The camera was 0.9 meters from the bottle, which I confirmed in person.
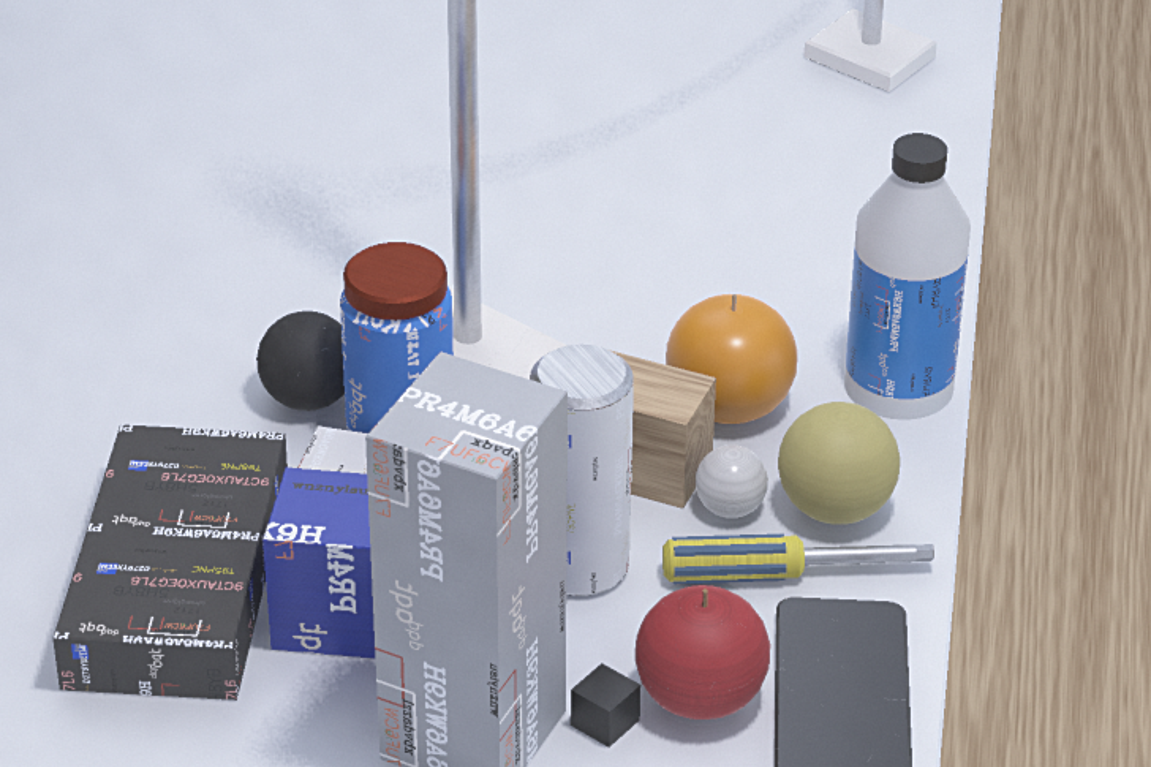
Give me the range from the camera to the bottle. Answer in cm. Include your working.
Distance from the camera: about 90.0 cm (as stated)
So the depth is 90.0 cm.
